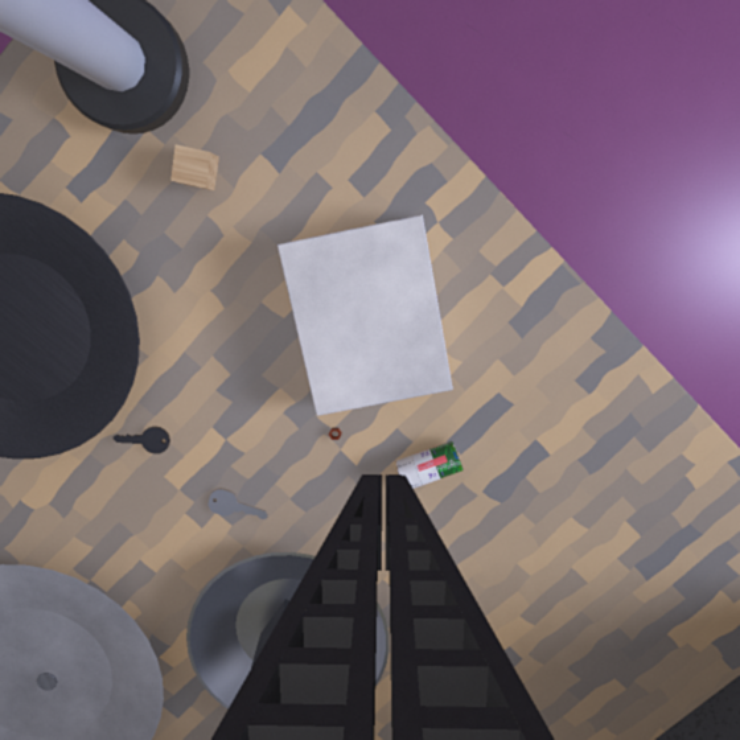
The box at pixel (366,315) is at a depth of 42.3 centimetres.
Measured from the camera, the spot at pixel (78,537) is 50.5 centimetres away.
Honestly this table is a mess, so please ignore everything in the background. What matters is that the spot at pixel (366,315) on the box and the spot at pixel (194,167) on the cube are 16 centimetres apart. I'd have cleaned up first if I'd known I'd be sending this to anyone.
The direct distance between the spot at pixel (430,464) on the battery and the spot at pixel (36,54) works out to 41.9 centimetres.
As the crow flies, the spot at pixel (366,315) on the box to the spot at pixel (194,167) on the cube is 16 centimetres.
